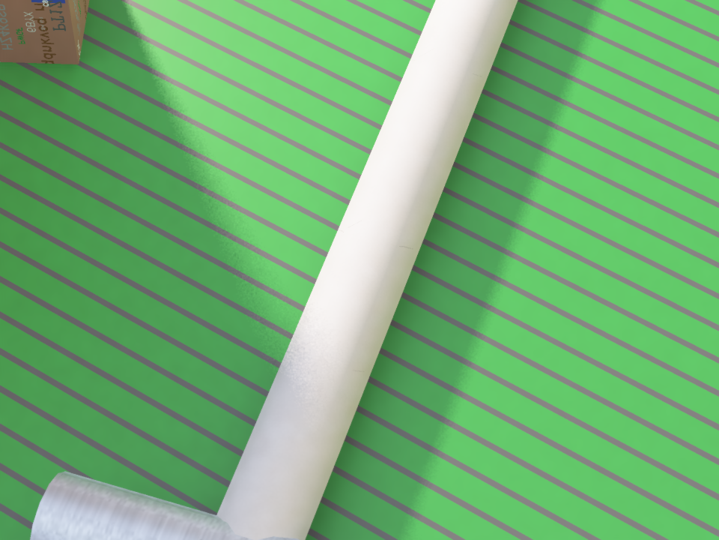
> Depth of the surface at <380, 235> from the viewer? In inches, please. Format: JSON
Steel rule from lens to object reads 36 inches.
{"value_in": 36}
